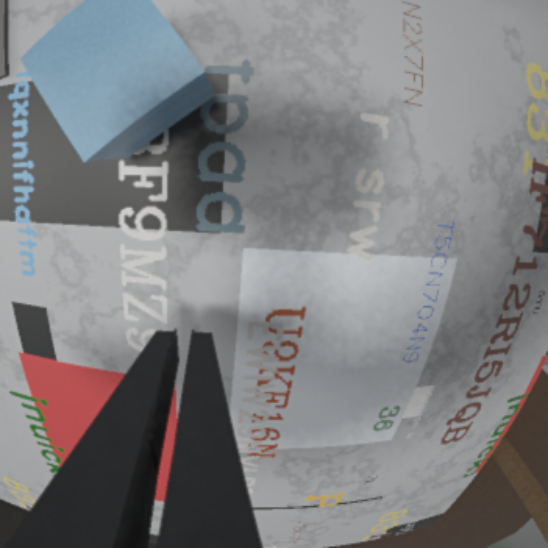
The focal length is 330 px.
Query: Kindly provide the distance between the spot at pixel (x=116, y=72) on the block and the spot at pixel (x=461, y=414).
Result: 182 mm
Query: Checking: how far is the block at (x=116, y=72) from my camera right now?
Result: 48 mm
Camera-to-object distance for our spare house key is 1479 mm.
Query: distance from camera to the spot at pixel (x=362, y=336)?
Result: 109 mm
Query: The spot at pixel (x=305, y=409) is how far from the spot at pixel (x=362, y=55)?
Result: 119 mm
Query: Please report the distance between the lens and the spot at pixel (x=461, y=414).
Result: 135 mm
